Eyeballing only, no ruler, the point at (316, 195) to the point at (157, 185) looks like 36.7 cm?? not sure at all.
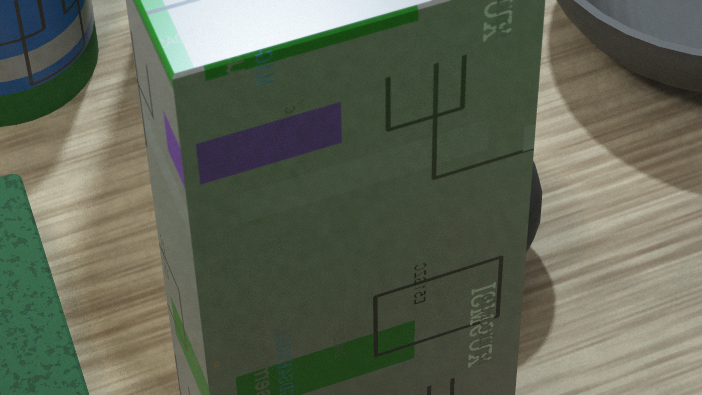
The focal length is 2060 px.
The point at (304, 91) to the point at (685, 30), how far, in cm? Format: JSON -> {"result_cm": 29}
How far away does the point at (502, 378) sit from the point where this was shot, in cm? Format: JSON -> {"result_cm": 56.3}
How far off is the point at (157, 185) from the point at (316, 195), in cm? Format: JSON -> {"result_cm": 4.4}
